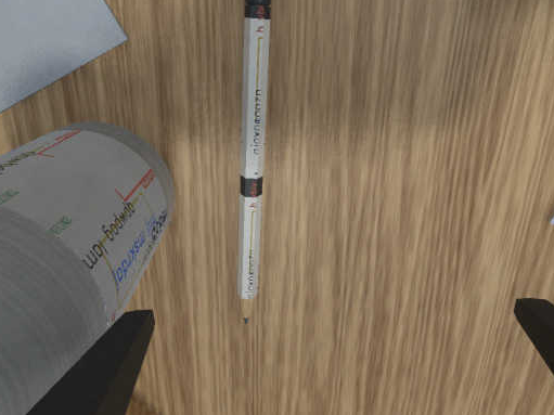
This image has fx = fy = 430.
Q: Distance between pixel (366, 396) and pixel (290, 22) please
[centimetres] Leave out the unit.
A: 17.4
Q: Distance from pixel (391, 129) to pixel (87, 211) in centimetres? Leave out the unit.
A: 10.9
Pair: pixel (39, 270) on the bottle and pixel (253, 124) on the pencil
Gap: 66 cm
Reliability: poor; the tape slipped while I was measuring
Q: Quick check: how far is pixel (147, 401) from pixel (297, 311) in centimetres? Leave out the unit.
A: 8.7
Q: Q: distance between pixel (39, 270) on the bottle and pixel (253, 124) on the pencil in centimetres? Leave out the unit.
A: 8.8
